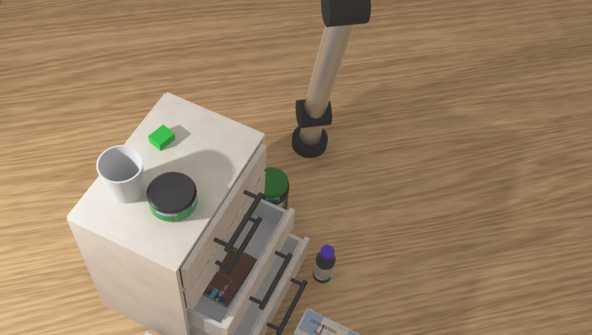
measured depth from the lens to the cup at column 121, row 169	1.186 m.
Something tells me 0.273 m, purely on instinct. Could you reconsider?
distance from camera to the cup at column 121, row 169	1.186 m.
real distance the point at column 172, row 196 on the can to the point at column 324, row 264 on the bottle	0.433 m.
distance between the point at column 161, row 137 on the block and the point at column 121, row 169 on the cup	0.099 m.
